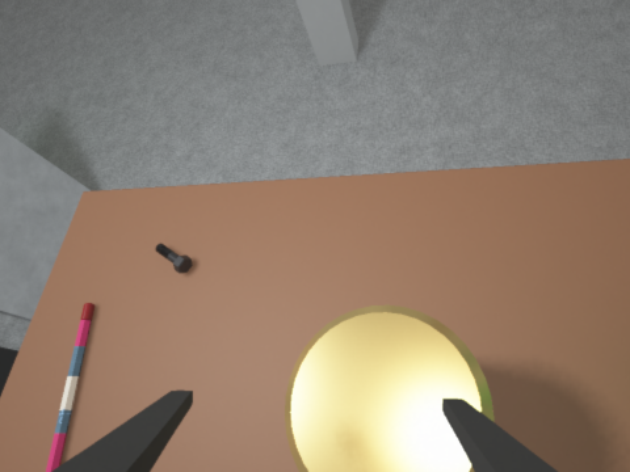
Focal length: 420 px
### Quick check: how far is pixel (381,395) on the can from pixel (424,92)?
1449 millimetres or so.

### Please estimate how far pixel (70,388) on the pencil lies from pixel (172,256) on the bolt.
That's roughly 117 millimetres.

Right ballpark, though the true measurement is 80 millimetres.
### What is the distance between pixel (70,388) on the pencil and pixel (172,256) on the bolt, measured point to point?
I get 80 millimetres.

